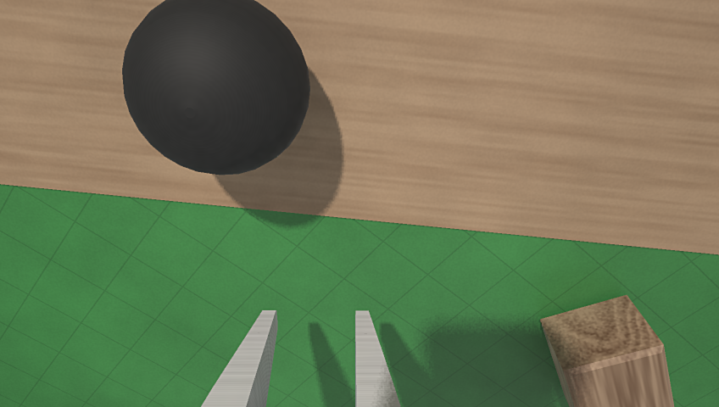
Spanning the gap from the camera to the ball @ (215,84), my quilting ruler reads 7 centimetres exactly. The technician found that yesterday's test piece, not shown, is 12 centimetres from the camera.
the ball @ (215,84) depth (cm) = 7
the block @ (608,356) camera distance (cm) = 11
